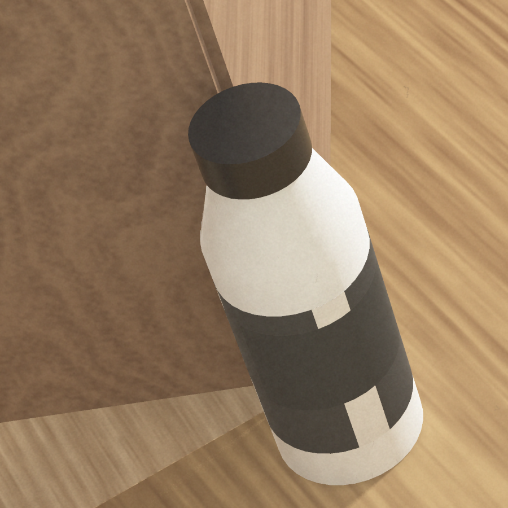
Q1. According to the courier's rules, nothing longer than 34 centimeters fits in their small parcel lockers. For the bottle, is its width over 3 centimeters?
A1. yes

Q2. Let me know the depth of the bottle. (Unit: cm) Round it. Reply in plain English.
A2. The bottle sits about 63 centimeters away.

